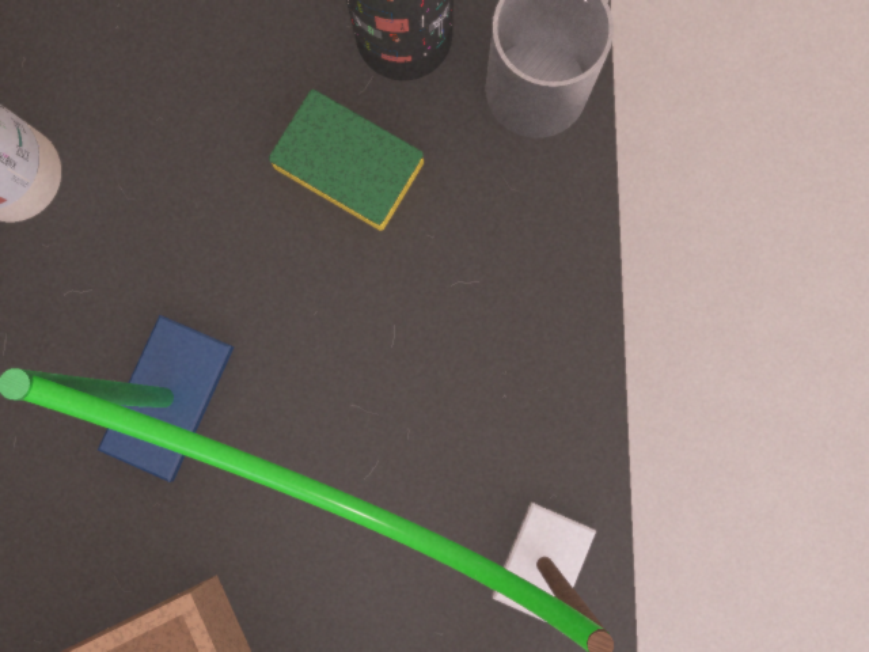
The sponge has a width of 7 cm.
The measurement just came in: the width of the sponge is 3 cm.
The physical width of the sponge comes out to 3 cm.
